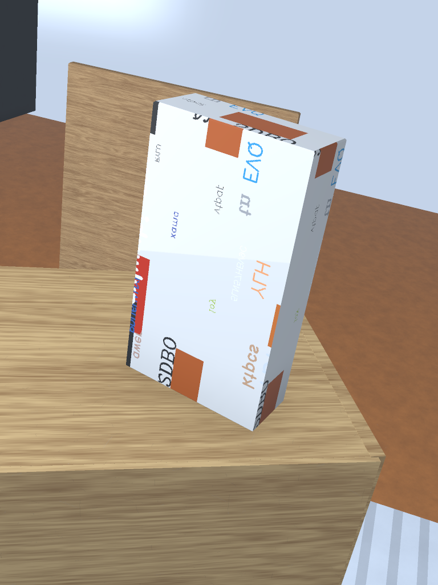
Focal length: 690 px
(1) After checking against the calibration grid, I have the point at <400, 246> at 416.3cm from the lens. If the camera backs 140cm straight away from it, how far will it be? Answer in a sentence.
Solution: That would be 556.3cm.
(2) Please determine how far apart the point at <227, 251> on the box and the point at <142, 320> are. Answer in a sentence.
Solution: The direct distance between the point at <227, 251> on the box and the point at <142, 320> works out to 7.8cm.
